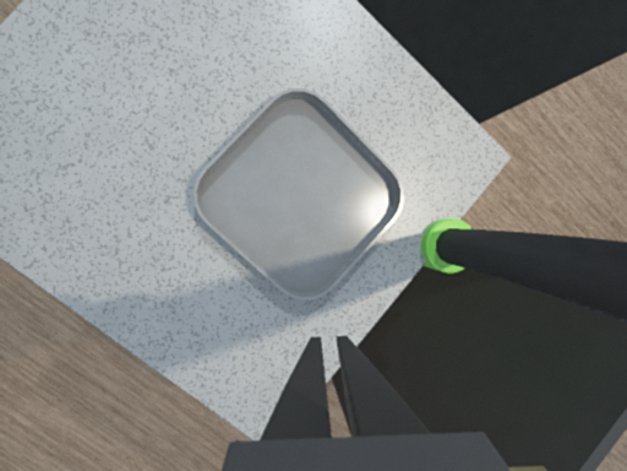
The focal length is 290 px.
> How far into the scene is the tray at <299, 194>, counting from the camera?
0.463 m
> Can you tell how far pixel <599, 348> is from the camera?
0.463 m
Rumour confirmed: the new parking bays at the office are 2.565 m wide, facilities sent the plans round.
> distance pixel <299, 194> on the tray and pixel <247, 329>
0.23 m
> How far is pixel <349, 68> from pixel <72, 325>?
1.374 m
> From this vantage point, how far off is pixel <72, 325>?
1.157 m
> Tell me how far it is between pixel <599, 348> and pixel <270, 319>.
0.525 m
